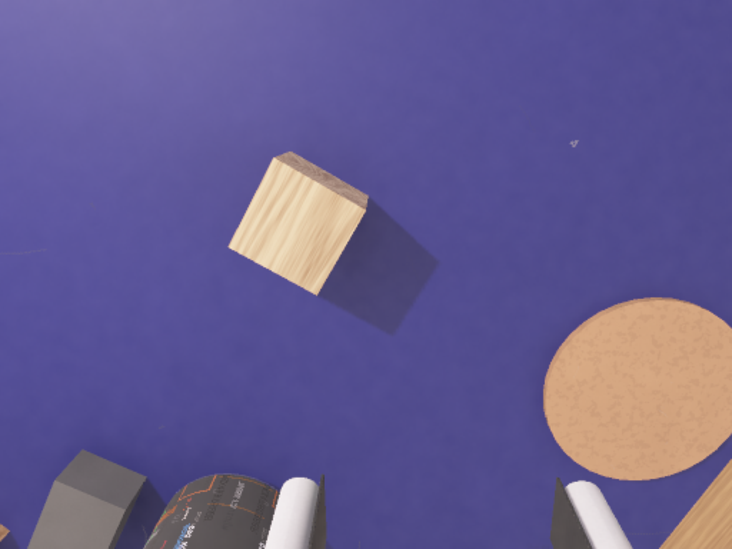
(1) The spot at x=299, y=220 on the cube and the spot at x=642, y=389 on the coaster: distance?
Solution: They're about 177 mm apart.
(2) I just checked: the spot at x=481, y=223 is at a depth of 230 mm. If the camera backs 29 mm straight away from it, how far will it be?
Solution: Going by the figure you gave, it's 259 mm.
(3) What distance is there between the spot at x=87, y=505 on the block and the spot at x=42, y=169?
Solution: Straight line: 154 mm.
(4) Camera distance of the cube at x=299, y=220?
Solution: 194 mm from the camera.
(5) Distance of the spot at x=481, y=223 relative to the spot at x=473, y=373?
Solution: Straight line: 71 mm.
